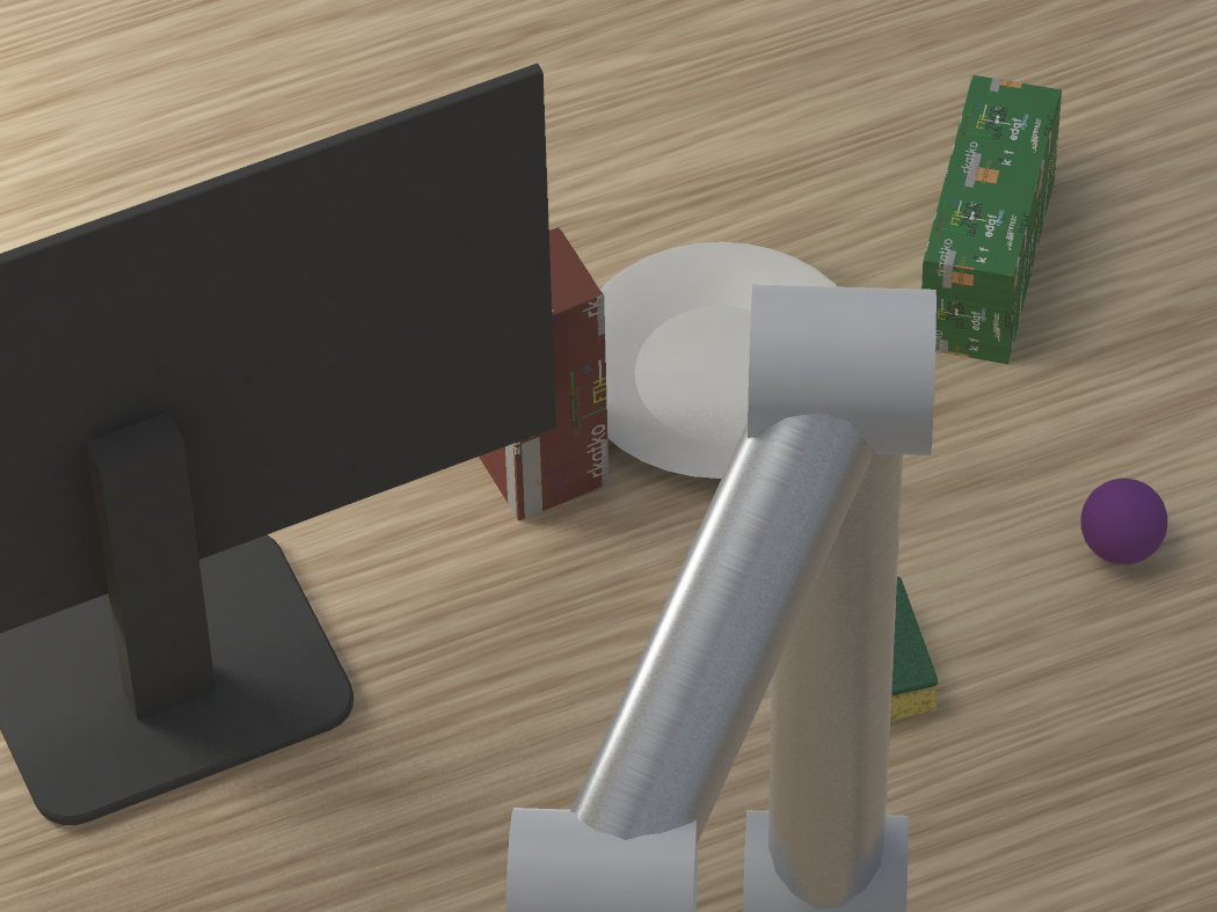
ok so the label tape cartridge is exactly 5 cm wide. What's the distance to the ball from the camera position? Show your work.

Real size ≈ 5.6 cm
Opposite edges: (1080, 521), (1167, 521)
Size in the image = 1167 - 1080 = 87 px
Focal length ≈ 5430 px
Distance from the camera = focal length · real size / size in the image = 5430 · 5.6 / 87 = 349.5 cm
